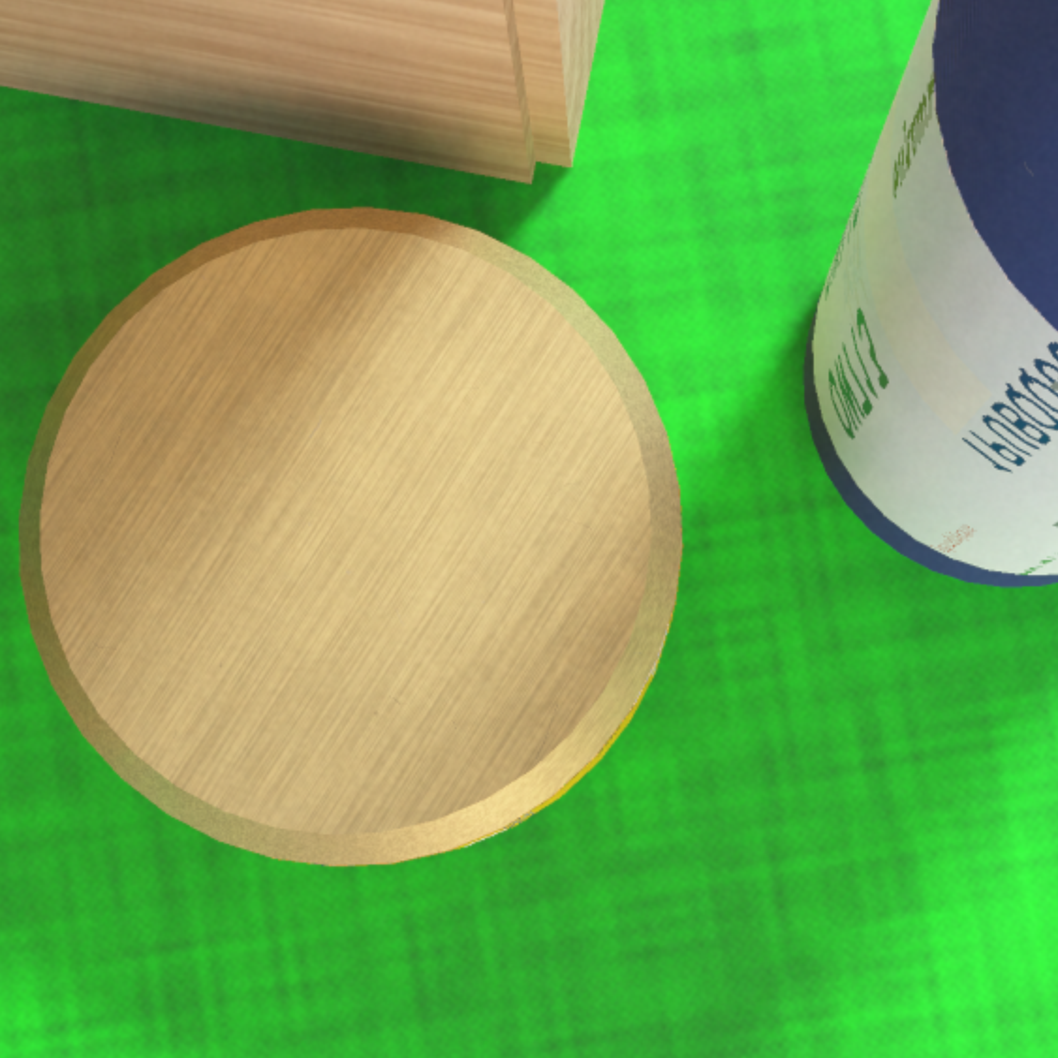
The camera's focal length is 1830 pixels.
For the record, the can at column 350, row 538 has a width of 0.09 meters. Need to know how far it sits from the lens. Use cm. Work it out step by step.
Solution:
Actual size = 9.0 cm (from the question)
Edges: (19, 536), (681, 536)
Size in the image = 681 − 19 = 662 px
Depth = focal length × actual size / size in the image = 1830 × 9.0 / 662 = 24.9 cm
